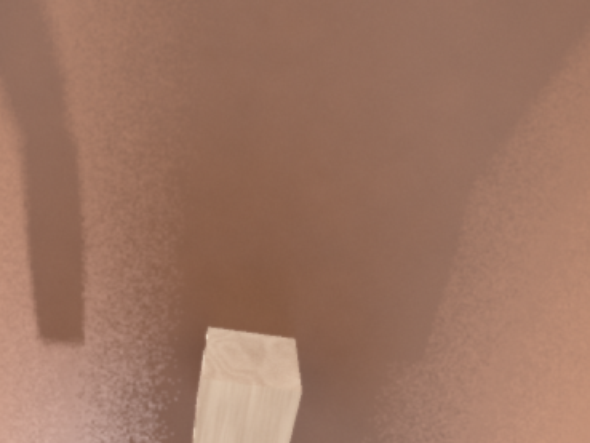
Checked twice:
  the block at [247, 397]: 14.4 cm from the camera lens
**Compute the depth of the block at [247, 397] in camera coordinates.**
14.4 cm.

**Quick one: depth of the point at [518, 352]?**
17 cm.

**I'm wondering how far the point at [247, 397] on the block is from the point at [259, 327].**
2.3 cm.

